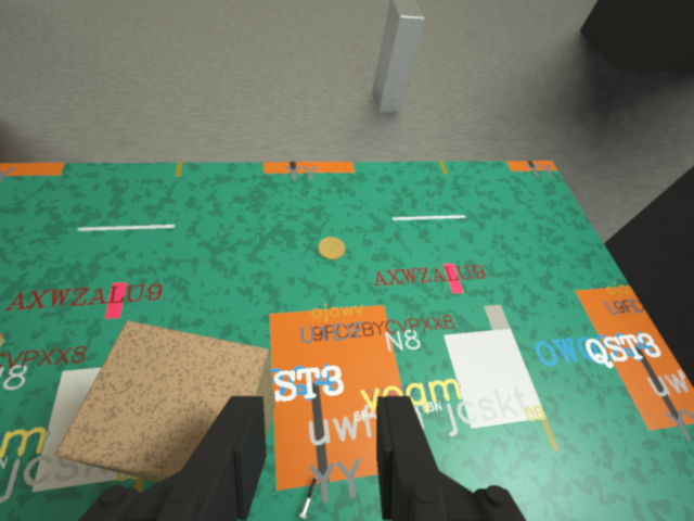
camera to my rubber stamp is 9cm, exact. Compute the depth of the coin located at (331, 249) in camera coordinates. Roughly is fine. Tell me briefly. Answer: 31cm.
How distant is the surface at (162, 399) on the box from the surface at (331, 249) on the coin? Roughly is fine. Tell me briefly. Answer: Looks like 19cm.
